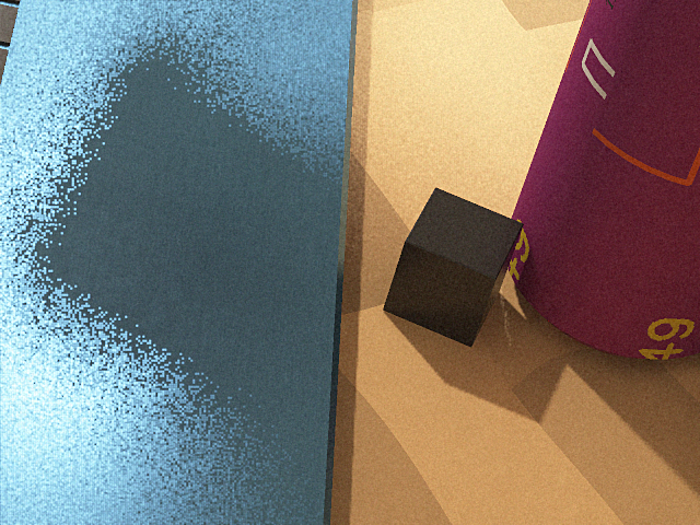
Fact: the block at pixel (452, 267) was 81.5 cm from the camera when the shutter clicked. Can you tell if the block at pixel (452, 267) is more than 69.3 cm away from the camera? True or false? true
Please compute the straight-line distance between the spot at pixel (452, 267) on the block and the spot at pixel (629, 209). 6.5 cm
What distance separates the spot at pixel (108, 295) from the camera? 78.8 cm
